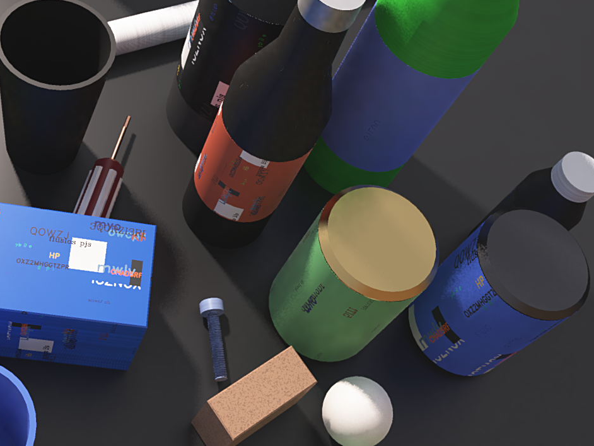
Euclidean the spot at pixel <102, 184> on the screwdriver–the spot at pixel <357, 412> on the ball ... 214 millimetres
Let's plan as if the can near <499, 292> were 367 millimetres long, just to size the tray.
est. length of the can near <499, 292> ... 125 millimetres
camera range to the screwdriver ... 586 millimetres
